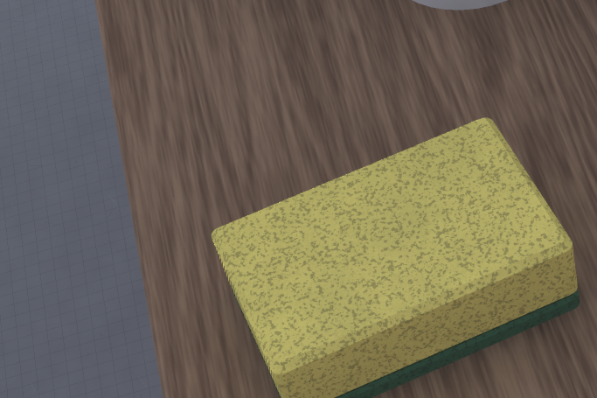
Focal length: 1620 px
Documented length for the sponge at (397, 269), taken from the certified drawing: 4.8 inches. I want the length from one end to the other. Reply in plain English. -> That's given as 4.8 inches.
